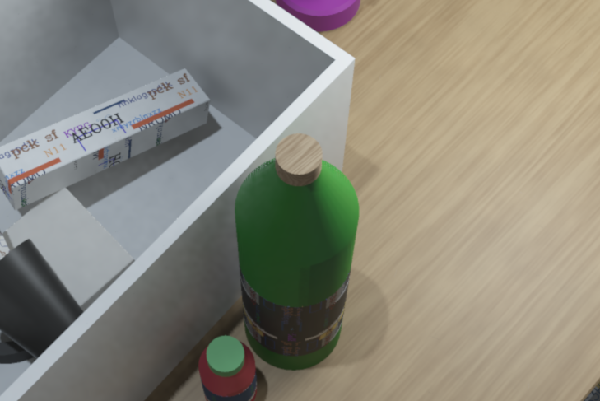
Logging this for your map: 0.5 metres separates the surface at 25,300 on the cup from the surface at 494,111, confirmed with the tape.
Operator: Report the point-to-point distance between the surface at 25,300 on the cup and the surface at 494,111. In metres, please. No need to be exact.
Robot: 0.5 metres
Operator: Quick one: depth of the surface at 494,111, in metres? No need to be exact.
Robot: ~1.02 metres
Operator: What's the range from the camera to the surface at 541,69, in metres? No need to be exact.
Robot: ~1.04 metres
